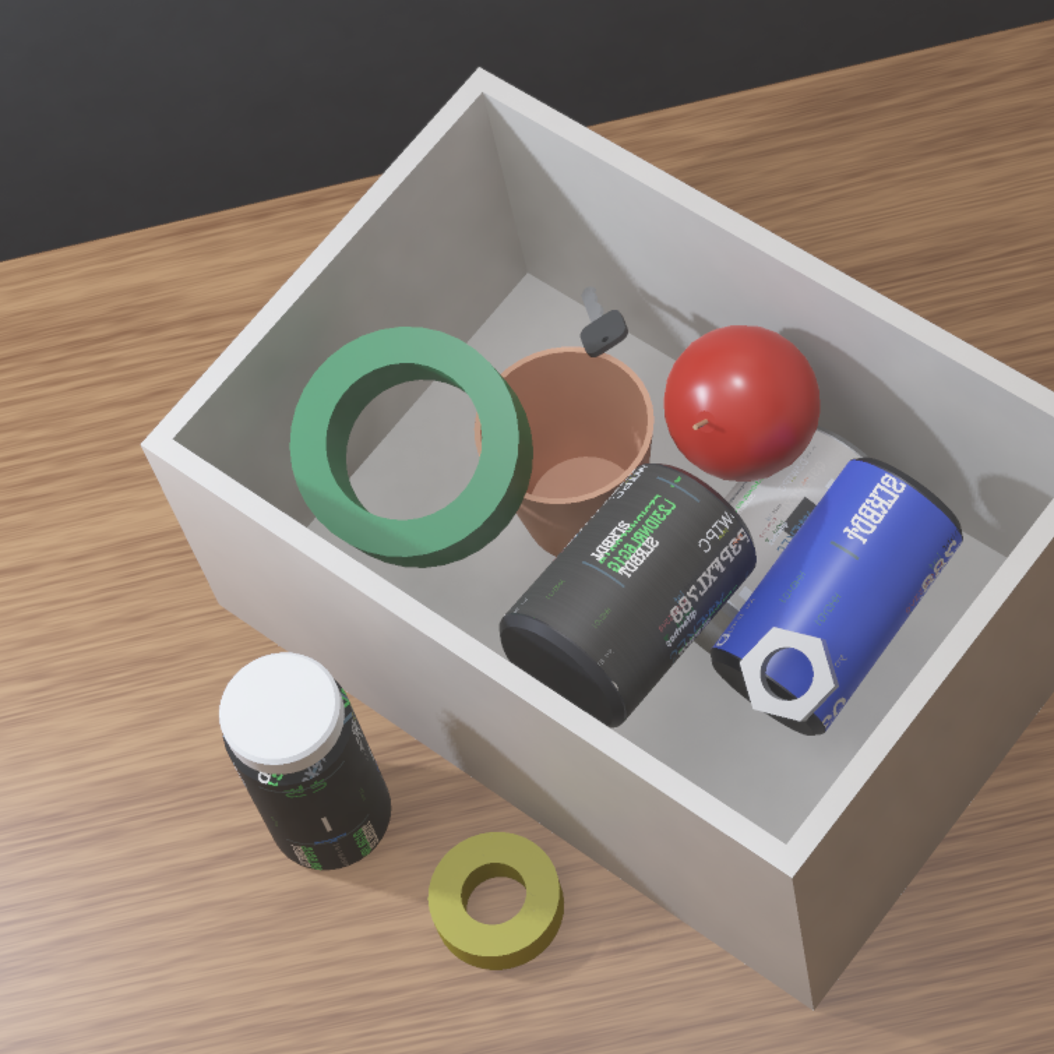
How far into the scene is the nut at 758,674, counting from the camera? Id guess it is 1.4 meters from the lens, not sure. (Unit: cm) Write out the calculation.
Real size ~ 4.5 cm
Edge pixels: (740, 662), (838, 686)
Apparent size = sqrt((838 - 740)**2 + (686 - 662)**2) = 101 px
Focal length ~ 3120 px
Distance = focal length * real size / apparent size = 3120 * 4.5 / 101 = 139.0 cm
